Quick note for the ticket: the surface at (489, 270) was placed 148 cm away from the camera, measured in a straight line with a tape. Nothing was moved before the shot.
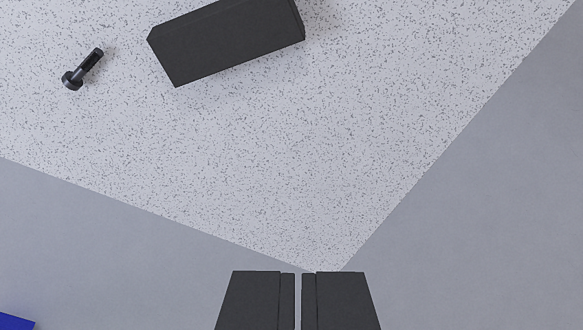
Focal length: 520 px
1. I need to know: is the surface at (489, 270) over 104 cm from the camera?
Yes.
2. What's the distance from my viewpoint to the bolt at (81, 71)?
About 39 cm.
